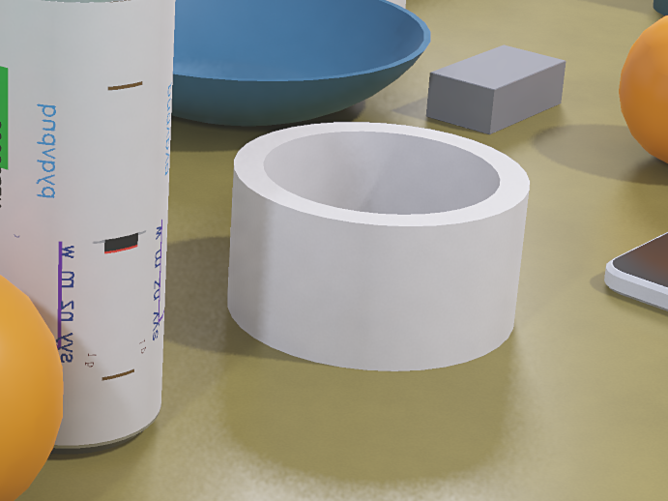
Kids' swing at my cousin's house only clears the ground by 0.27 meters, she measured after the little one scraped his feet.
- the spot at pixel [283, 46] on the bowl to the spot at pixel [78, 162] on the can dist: 0.389 meters
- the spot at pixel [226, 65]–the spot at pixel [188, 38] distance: 0.027 meters
